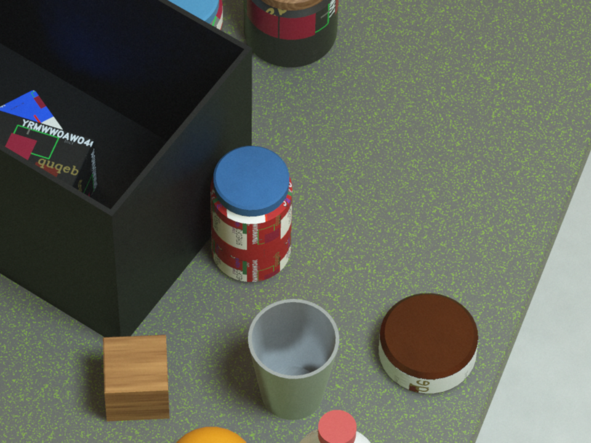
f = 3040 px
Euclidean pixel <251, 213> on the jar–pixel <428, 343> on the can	19 centimeters
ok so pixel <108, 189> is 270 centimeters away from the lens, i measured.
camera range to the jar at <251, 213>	256 centimeters
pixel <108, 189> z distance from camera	270 centimeters
